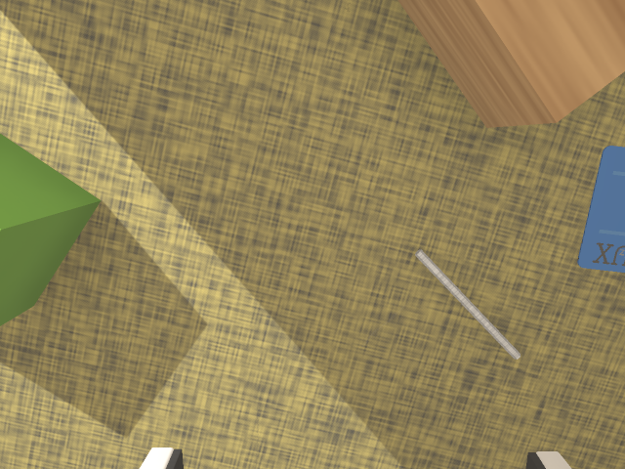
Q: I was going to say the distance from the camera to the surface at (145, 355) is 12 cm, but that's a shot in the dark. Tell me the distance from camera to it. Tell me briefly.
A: It's about 21.9 cm away.
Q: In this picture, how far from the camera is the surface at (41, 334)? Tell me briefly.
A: Roughly 21.6 cm from the viewpoint.
